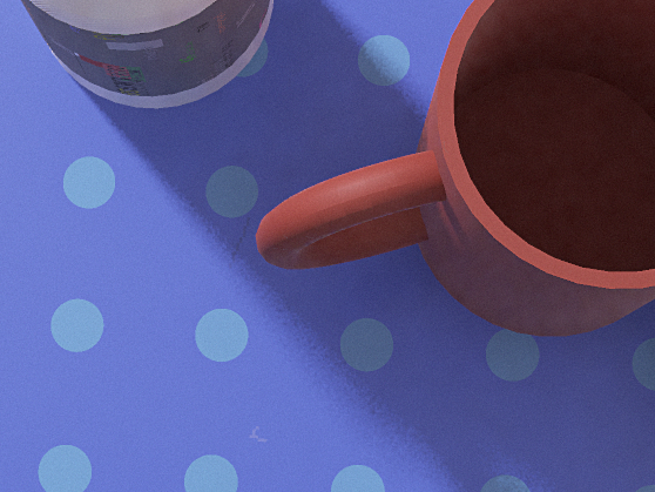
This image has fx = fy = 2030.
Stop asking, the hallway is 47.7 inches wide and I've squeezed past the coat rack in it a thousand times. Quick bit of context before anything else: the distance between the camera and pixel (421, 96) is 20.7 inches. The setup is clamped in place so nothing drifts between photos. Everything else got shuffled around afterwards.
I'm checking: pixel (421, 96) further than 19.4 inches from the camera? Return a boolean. true
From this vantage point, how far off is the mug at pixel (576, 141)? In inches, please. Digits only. 20.5
